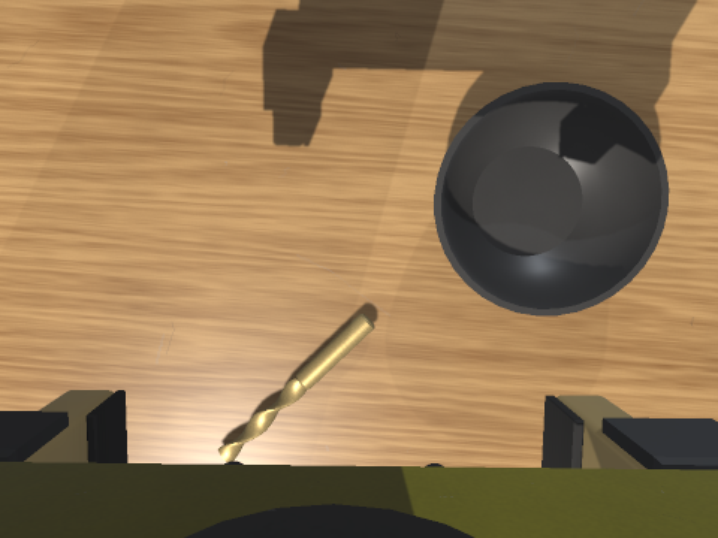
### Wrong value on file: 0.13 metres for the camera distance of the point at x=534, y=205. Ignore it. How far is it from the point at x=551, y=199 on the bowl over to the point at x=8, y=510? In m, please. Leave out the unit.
0.24

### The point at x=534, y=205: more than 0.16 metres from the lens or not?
Yes.

